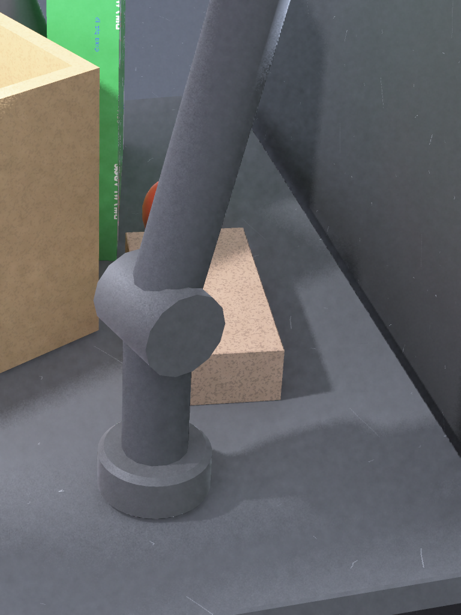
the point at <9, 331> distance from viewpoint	116 centimeters
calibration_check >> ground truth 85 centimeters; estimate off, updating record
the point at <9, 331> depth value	85 centimeters
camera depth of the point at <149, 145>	109 centimeters
